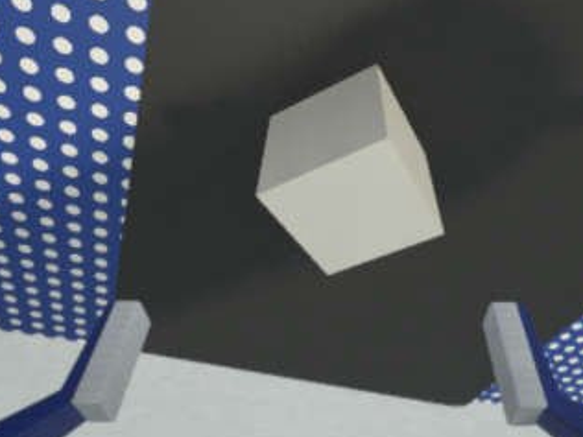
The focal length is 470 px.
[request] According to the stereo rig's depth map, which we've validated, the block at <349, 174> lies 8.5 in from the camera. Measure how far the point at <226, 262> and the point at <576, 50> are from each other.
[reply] 11 in
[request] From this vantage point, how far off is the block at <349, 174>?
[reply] 8.5 in
